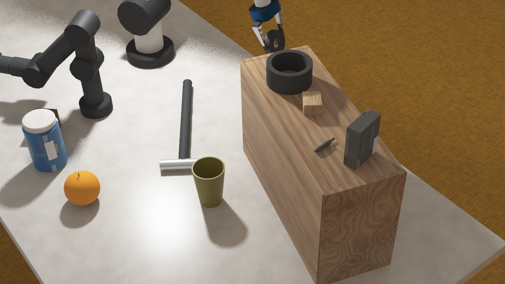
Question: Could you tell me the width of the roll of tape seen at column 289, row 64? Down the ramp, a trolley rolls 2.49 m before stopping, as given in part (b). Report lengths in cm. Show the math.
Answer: Depth ≈ 142.0 cm
Endpoints: (266, 72), (312, 72)
Span in the image = 312 - 266 = 46 px
Focal length ≈ 690 px
Physical span = depth × span in the image / focal length = 142.0 × 46 / 690 = 9.5 cm
